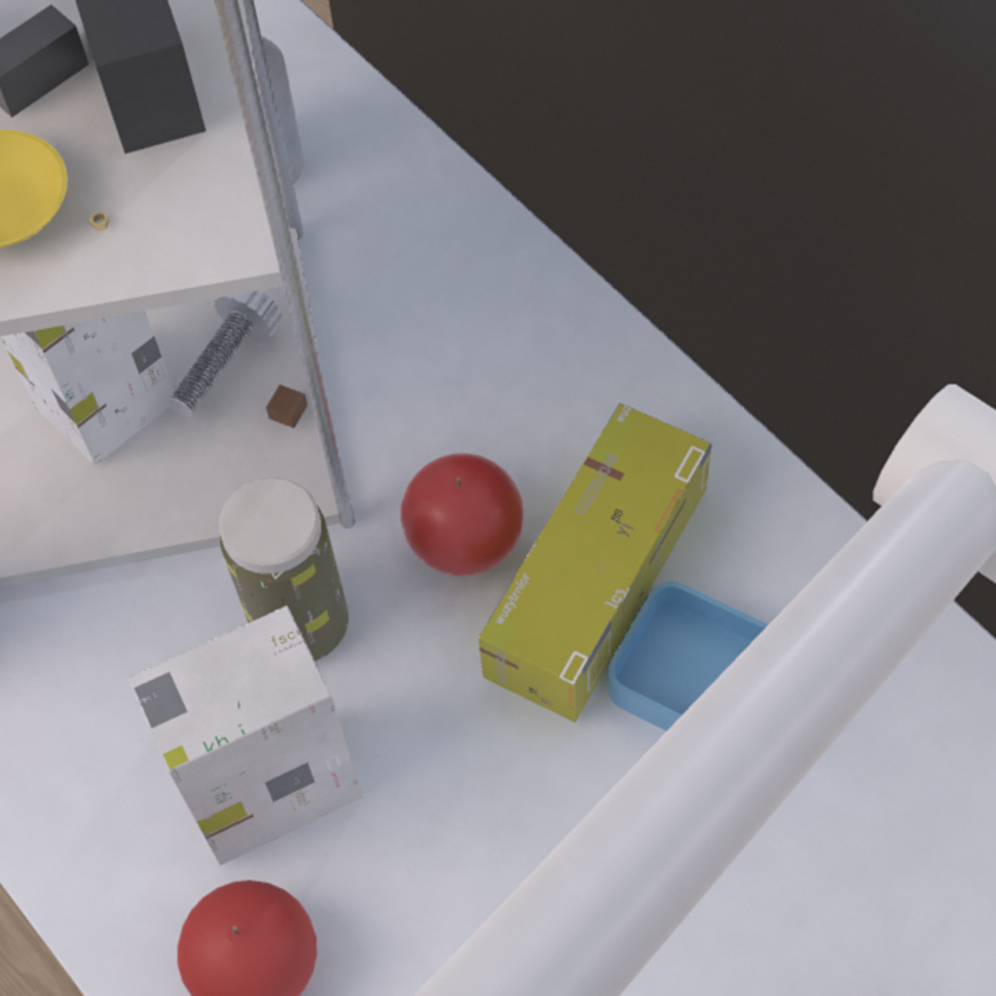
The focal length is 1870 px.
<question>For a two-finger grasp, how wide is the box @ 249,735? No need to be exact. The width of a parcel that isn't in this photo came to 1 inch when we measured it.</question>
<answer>4 inches</answer>
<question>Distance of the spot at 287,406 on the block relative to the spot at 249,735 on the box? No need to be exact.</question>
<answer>13 inches</answer>
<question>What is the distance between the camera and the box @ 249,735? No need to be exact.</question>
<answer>42 inches</answer>
